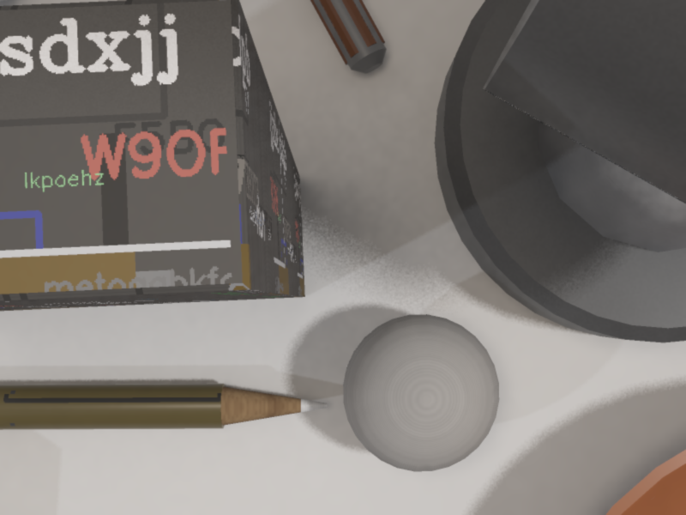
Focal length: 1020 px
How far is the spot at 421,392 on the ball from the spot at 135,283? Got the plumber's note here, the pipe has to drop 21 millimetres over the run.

147 millimetres

